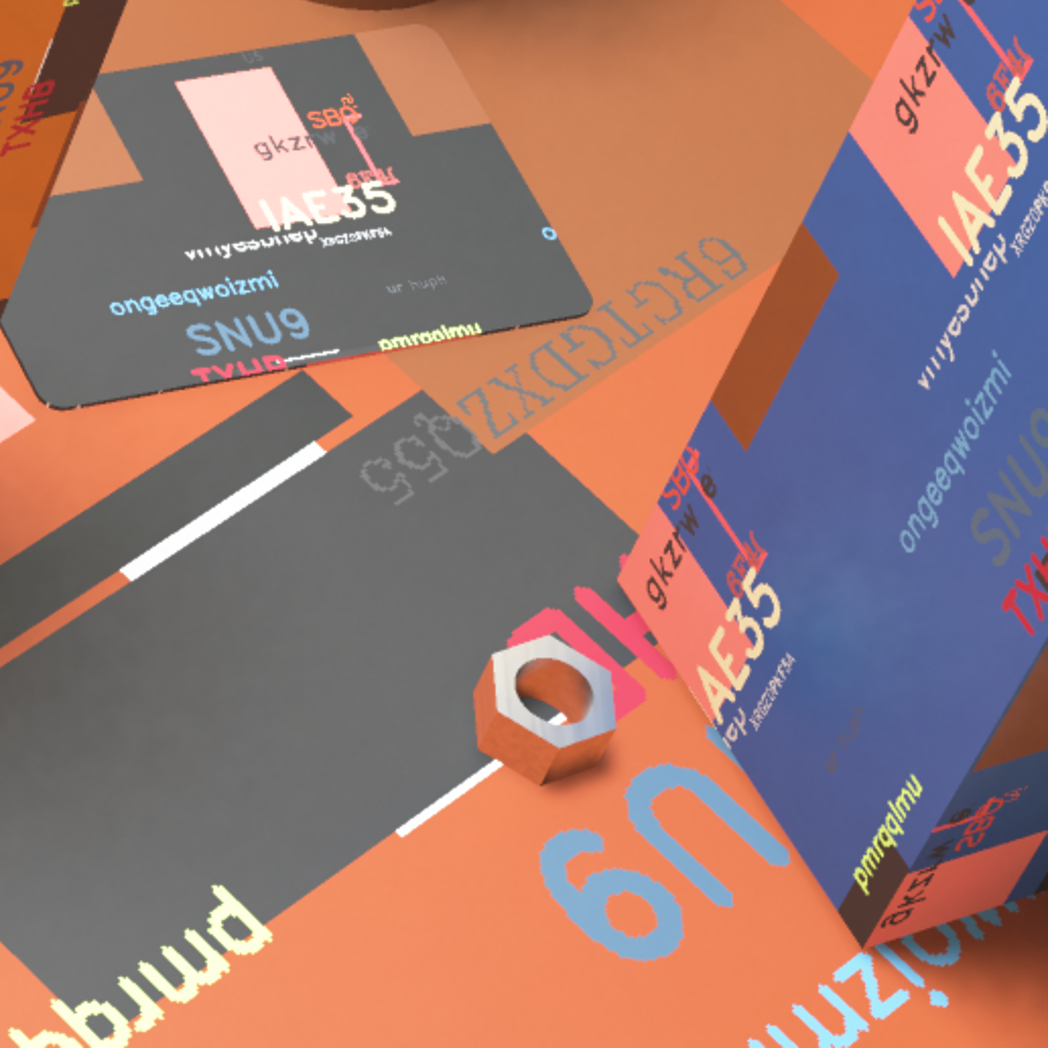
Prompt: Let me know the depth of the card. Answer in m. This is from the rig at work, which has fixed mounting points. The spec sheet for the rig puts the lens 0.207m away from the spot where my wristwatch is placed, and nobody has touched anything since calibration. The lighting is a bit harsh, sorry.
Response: approximately 0.976m

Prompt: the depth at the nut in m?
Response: approximately 0.931m

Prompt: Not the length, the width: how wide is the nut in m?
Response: approximately 0.018m

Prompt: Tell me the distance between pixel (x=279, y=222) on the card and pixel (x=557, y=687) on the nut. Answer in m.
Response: approximately 0.083m

